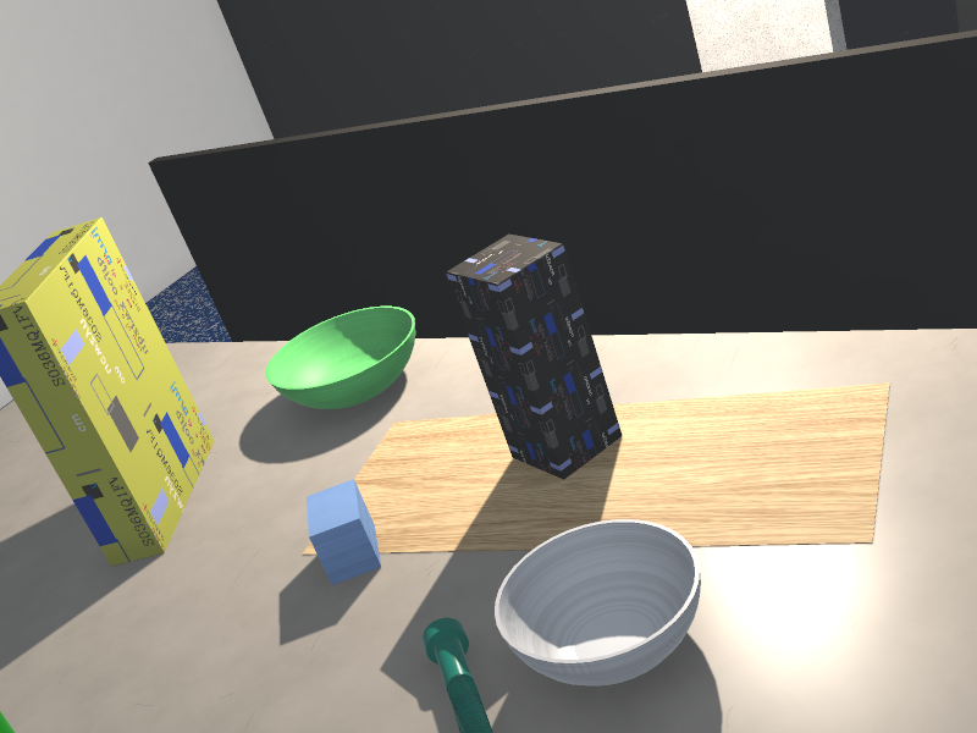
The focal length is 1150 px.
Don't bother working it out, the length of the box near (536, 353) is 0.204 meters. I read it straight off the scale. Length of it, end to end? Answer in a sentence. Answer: It's 0.204 meters.
